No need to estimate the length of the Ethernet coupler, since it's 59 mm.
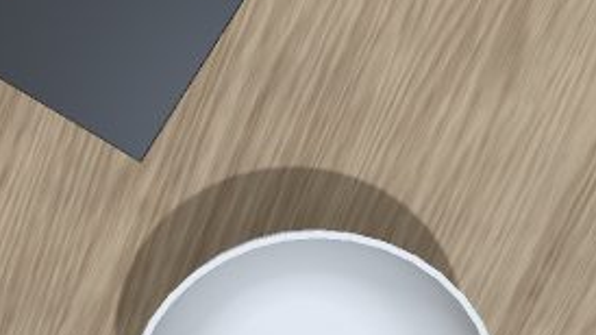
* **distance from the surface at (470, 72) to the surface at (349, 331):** 129 mm
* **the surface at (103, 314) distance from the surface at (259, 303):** 72 mm
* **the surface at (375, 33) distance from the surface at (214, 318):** 146 mm
